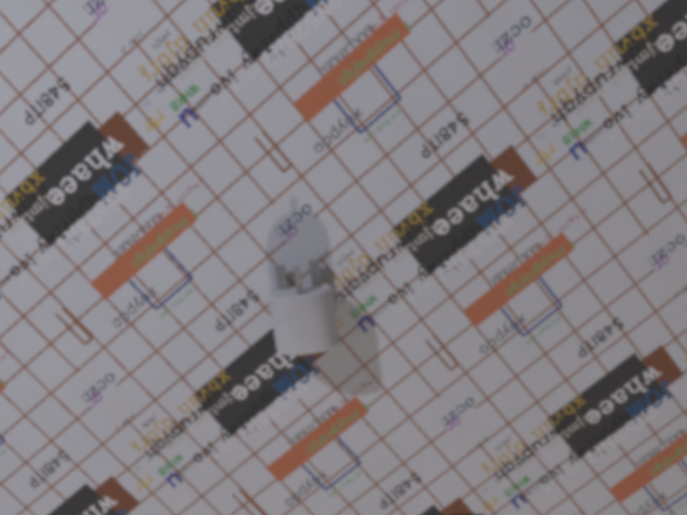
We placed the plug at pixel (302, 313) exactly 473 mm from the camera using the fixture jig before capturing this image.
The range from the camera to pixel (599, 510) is 556 mm.
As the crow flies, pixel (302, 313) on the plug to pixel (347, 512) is 178 mm.
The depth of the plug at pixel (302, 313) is 473 mm.
